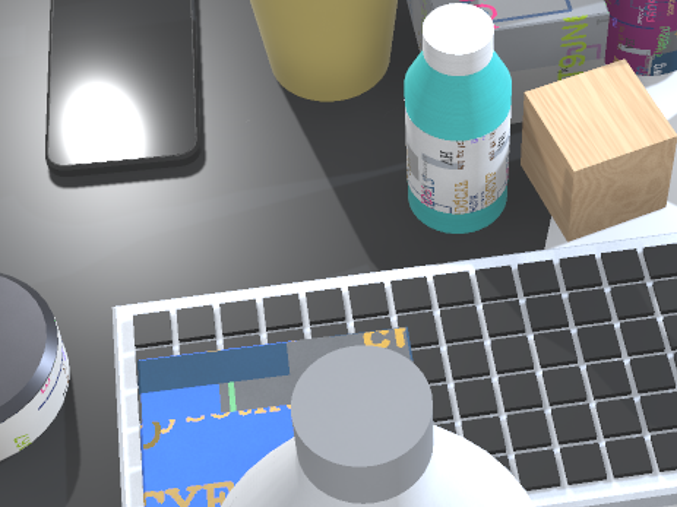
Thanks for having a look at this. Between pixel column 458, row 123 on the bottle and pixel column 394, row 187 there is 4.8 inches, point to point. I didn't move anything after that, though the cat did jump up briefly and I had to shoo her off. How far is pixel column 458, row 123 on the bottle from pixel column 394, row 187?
4.8 inches
